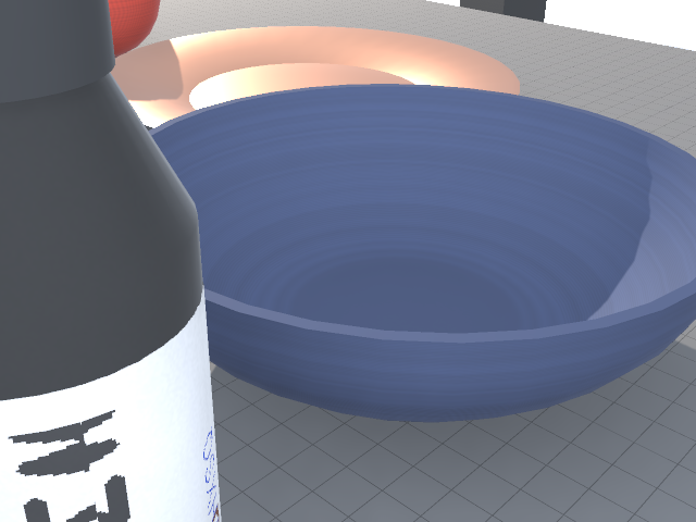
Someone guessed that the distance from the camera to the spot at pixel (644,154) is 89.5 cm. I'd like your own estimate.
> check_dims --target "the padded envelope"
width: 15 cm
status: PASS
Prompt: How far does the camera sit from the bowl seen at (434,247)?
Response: The depth at the bowl seen at (434,247) is 26.7 cm.

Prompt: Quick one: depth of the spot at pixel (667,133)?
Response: The spot at pixel (667,133) is at a depth of 38.3 cm.

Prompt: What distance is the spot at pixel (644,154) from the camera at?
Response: Measured from the camera, the spot at pixel (644,154) is 24.2 cm away.

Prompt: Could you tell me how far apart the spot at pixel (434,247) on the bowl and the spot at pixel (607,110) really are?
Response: The straight-line distance between the spot at pixel (434,247) on the bowl and the spot at pixel (607,110) is 19 cm.

